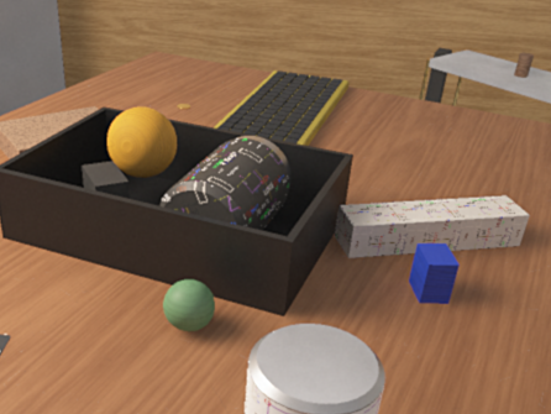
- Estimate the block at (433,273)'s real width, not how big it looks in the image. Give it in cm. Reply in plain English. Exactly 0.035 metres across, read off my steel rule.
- The block at (433,273) has a width of 3.5 centimeters.
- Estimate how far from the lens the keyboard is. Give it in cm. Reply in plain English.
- Along the camera's viewing axis, the keyboard is 85.5 centimeters out.
